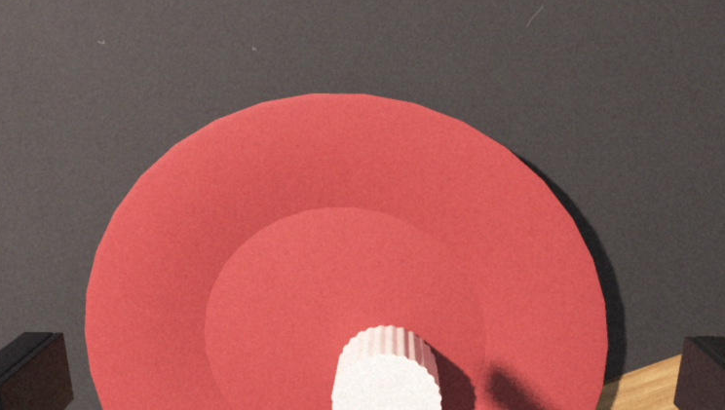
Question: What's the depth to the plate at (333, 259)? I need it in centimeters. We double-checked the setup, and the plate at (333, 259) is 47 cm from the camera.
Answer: 47 cm.

